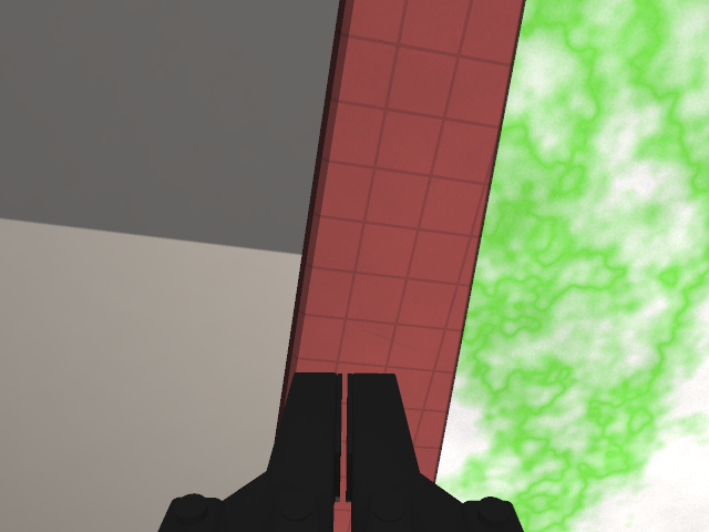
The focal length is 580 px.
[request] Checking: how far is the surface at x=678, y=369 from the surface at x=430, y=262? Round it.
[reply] 10 cm
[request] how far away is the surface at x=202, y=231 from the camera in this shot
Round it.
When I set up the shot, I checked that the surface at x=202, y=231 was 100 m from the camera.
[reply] Roughly 104 cm. The 100 m figure must have the wrong number or unit.
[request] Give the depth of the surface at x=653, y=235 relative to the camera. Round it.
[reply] I'd say 19 cm.
